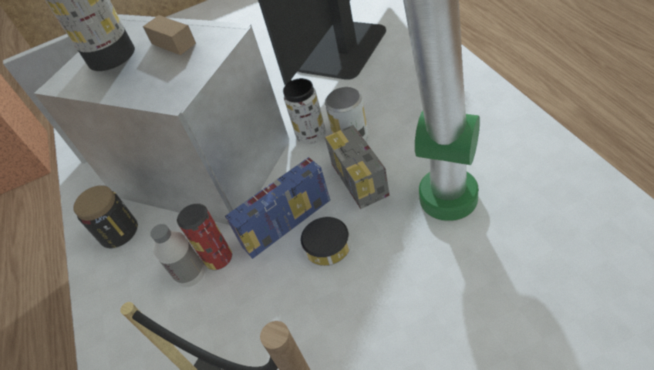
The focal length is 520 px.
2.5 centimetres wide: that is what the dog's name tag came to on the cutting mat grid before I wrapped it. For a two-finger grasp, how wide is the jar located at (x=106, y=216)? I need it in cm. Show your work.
Distance from the camera ≈ 96.0 cm
Edge pixels: (89, 231), (122, 201)
Size in pixels = sqrt((122 - 89)^2 + (231 - 201)^2) = 45 px
Actual size = distance from the camera * size in pixels / focal length = 96.0 * 45 / 520 = 8.3 cm
